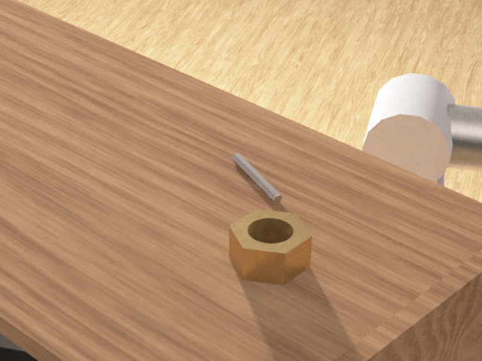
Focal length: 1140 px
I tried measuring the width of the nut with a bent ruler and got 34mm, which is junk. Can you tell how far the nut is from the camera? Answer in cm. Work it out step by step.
Actual span ~ 3.6 cm
Edge pixels: (229, 242), (310, 251)
Span in the image = sqrt((310 - 229)**2 + (251 - 242)**2) = 81 px
Depth = focal length * actual span / span in the image = 1140 * 3.6 / 81 = 50.7 cm
